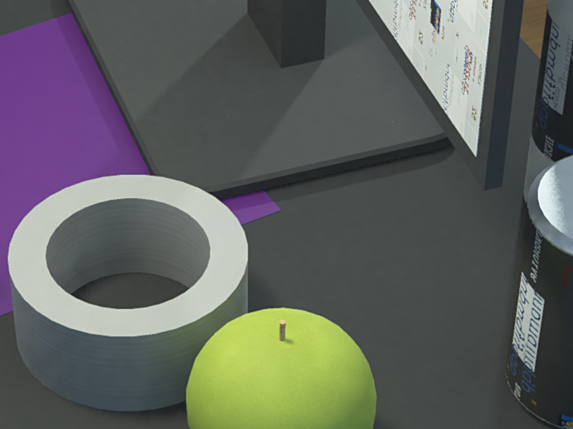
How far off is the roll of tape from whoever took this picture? 971mm.
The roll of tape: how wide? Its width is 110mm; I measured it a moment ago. 110mm.
